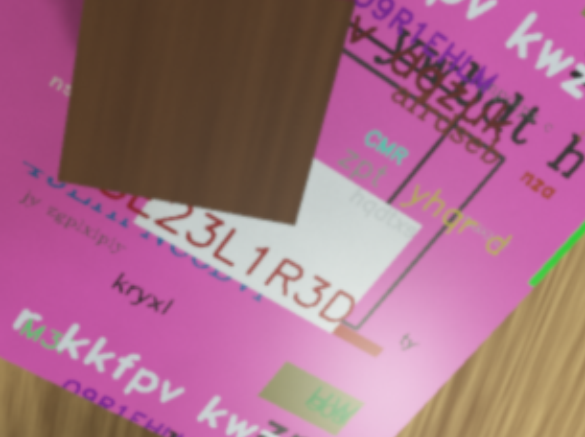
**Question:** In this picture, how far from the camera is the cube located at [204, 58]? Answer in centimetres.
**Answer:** The range from the camera to the cube located at [204, 58] is 17.2 cm.

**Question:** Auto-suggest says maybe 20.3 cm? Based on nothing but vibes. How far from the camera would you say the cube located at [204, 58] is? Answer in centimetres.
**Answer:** The scene depth at the cube located at [204, 58] is 17.2 cm.

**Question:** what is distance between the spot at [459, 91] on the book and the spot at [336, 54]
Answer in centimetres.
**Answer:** The Euclidean distance from the spot at [459, 91] on the book to the spot at [336, 54] measures 5.8 cm.

